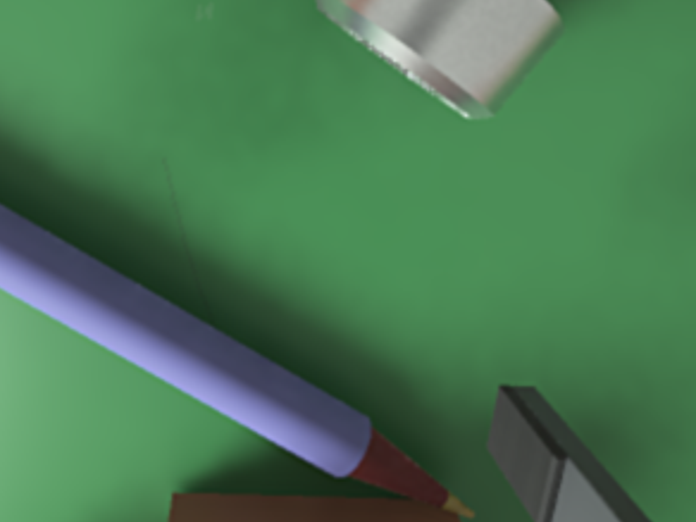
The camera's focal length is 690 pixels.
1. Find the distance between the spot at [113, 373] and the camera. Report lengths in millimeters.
Approximately 132 millimetres.
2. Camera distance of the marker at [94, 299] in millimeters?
Approximately 112 millimetres.
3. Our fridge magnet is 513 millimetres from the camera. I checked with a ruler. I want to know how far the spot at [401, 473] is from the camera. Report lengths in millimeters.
Approximately 136 millimetres.
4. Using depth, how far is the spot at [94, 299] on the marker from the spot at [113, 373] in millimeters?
Approximately 25 millimetres.
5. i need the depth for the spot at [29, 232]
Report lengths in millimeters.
Approximately 110 millimetres.
